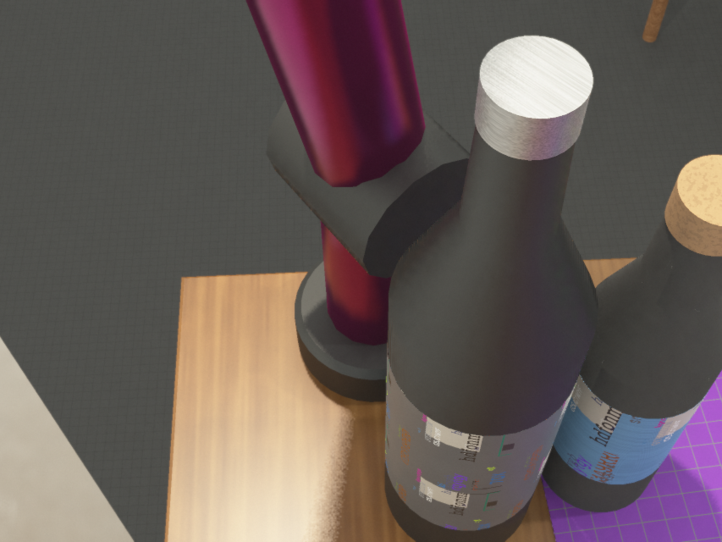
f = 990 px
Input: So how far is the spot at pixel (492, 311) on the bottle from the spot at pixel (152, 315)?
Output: 140.6 cm
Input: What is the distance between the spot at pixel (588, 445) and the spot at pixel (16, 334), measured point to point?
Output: 138.1 cm
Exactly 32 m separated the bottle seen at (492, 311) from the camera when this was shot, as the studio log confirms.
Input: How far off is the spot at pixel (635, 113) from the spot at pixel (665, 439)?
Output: 156.1 cm
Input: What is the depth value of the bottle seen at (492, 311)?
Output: I think there's been a mix-up: it looks like 32.2 cm, not 32 m.
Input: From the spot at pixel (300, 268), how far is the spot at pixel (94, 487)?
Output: 86.7 cm
